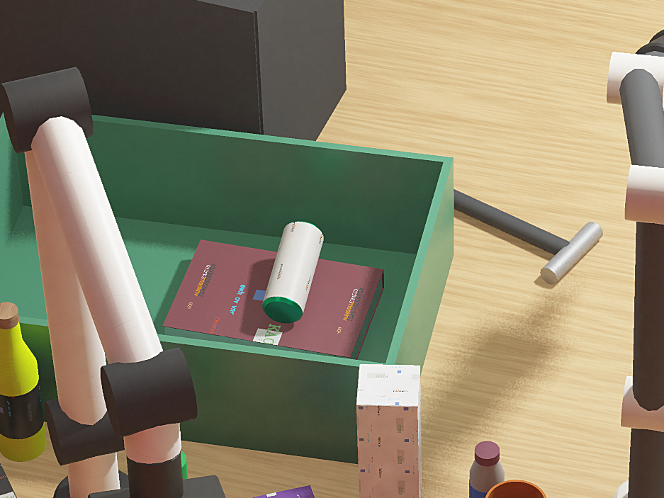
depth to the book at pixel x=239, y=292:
4.31 m
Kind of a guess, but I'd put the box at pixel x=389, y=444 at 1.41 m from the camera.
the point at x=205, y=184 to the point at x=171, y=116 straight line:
0.1 m
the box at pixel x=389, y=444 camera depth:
3.95 m
